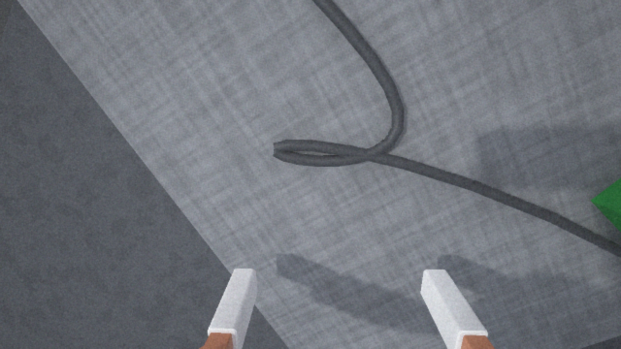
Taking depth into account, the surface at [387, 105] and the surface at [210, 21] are 0.09 meters apart.
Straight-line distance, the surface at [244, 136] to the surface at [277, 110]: 0.02 meters.
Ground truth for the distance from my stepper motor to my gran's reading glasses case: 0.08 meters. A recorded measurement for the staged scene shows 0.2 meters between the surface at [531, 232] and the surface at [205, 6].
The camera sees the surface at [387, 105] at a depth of 0.13 meters.
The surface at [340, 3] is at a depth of 0.12 meters.
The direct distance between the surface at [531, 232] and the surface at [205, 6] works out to 0.2 meters.
